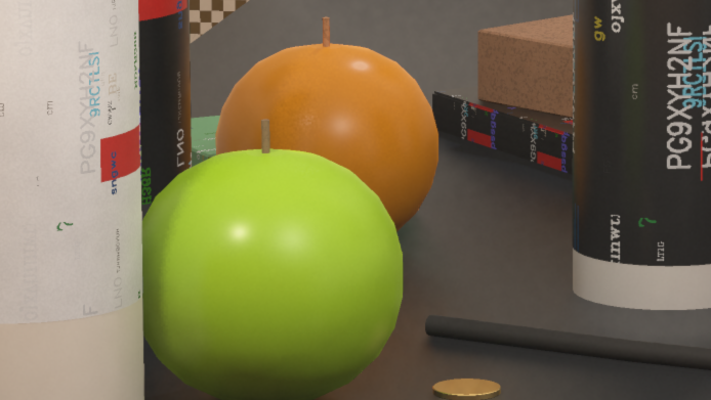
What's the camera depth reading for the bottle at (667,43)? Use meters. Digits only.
1.6
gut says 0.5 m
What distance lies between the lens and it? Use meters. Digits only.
1.6
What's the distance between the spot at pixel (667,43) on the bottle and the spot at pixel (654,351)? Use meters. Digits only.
0.1
